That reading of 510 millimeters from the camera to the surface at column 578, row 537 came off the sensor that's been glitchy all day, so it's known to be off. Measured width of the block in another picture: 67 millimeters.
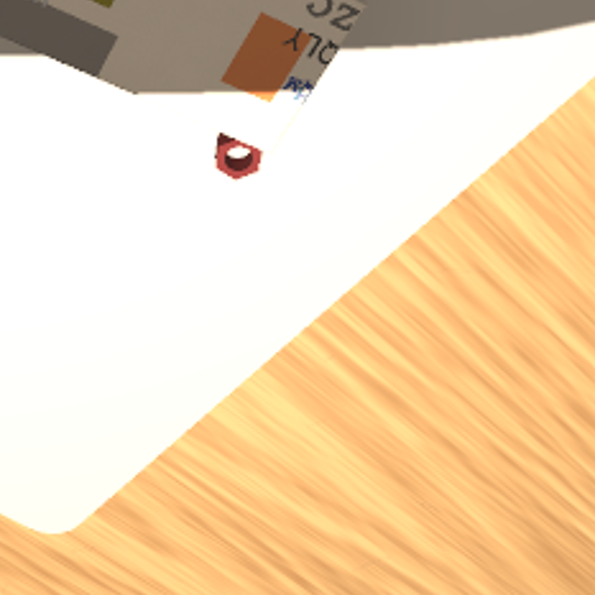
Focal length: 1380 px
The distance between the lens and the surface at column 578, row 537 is 544 millimeters.
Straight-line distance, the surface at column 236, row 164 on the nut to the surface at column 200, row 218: 25 millimeters.
